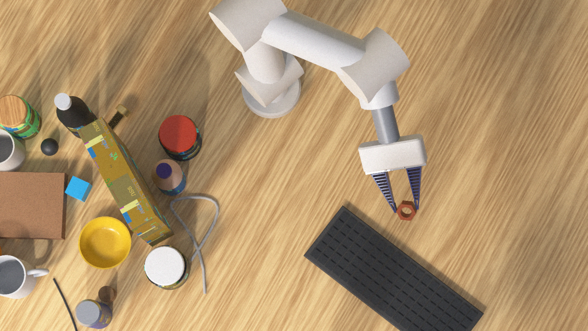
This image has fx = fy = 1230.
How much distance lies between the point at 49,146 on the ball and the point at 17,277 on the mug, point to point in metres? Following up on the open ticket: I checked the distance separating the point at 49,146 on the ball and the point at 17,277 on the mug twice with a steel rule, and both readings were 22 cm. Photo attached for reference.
0.22
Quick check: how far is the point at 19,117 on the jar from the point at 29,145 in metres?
0.11
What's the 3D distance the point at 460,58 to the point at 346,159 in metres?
0.26
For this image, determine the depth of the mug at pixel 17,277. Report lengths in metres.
2.01
